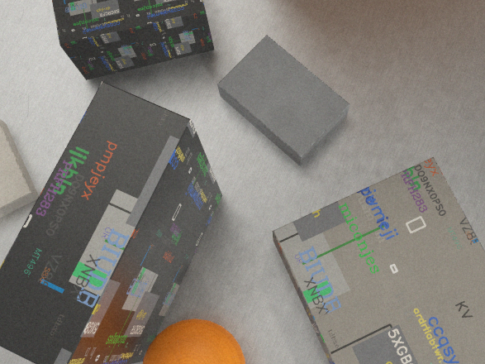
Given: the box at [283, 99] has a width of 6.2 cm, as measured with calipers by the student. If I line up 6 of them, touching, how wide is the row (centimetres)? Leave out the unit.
37.2
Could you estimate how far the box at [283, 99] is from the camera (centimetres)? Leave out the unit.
51.2
